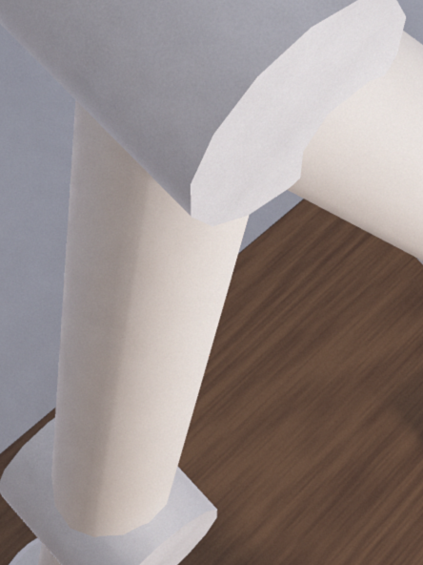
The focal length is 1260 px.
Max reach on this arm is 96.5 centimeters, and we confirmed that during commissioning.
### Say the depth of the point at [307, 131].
36 centimeters

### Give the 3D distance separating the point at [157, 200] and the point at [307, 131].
5.4 centimeters

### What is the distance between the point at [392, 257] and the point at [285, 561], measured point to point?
29.4 centimeters

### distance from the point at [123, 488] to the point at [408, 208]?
24.3 centimeters

